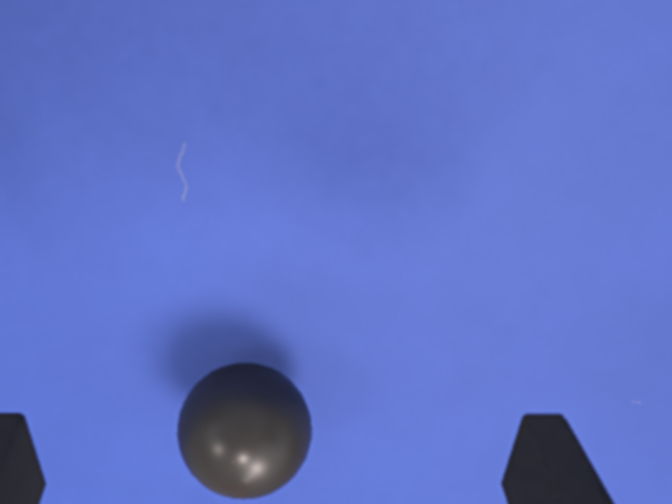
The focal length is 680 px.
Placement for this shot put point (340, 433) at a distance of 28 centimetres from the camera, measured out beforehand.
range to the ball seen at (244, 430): 22 centimetres
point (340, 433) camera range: 28 centimetres
